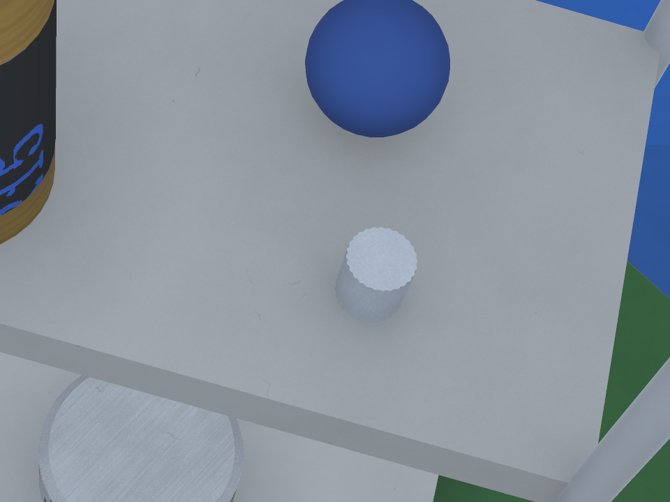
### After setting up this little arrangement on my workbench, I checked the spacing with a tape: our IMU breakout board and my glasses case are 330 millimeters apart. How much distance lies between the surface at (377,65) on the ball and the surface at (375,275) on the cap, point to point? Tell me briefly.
56 millimeters or so.

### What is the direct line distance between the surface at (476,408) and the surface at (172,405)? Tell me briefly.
Somewhere around 277 millimeters.

